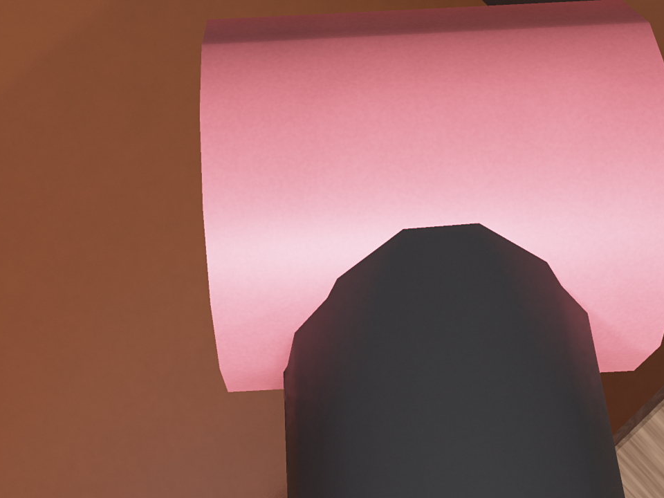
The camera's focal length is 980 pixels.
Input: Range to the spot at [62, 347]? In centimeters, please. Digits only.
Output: 141.6
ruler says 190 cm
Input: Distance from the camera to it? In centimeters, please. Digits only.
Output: 190
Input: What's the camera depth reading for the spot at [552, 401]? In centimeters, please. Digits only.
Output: 21.1
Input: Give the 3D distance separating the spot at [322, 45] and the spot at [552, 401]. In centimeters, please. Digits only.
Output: 10
